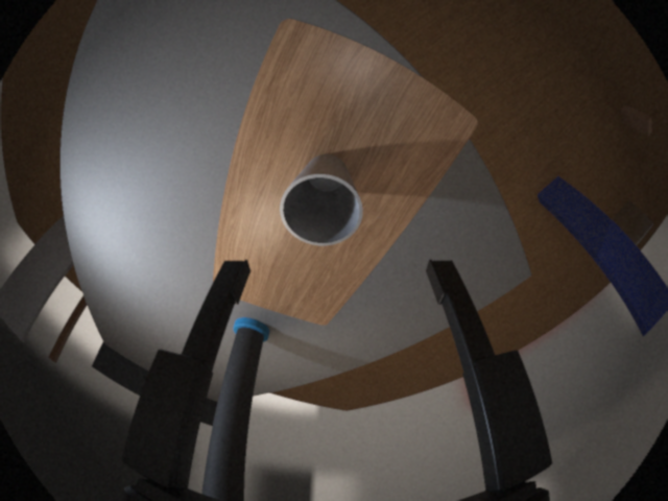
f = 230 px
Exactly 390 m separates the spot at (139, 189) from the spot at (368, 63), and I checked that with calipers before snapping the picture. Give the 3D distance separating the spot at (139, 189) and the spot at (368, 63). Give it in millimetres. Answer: That 390 m doesn't fit this picture. I'd estimate 388mm.
